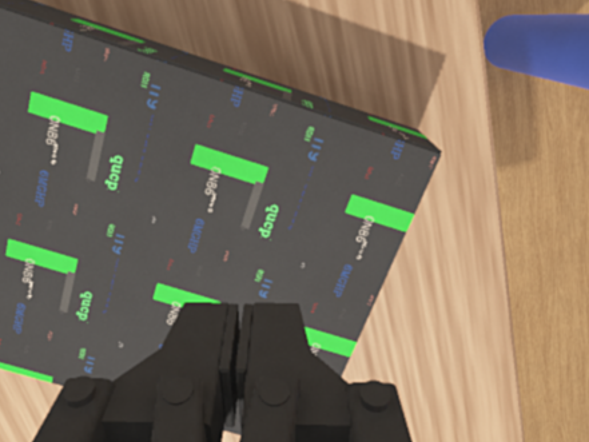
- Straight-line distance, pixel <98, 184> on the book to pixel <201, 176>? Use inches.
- 1.4 inches
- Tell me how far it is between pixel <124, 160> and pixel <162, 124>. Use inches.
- 0.7 inches
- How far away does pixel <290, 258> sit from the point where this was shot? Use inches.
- 7.1 inches
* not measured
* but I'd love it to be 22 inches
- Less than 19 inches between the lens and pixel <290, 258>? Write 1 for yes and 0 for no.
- 1
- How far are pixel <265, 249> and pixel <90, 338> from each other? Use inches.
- 3.1 inches
